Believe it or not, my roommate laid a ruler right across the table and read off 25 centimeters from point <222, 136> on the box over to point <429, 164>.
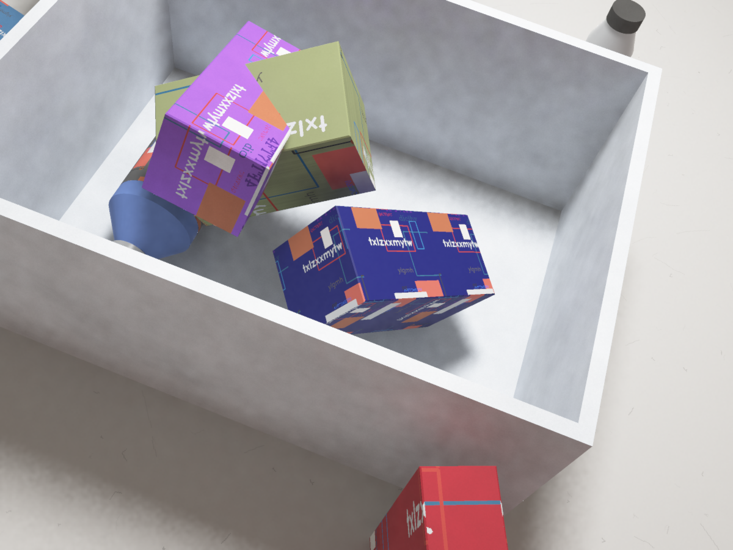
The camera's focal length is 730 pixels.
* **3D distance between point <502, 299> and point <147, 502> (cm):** 27.4
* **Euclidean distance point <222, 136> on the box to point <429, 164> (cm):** 25
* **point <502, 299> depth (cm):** 52.9
